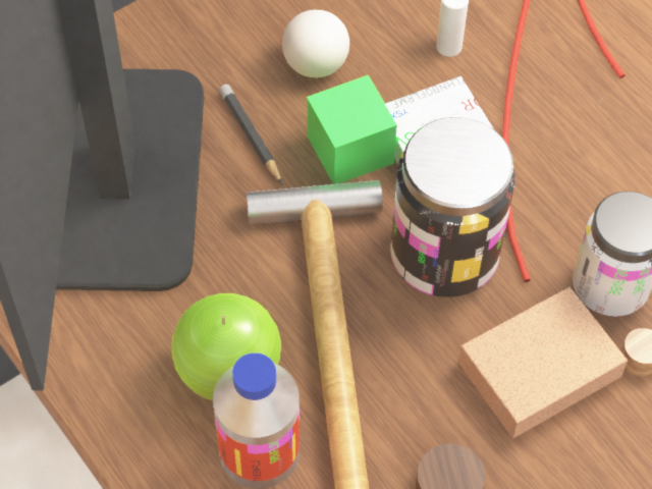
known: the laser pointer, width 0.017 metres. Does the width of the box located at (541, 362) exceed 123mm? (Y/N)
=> N
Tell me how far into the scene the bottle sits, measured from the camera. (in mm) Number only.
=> 1064
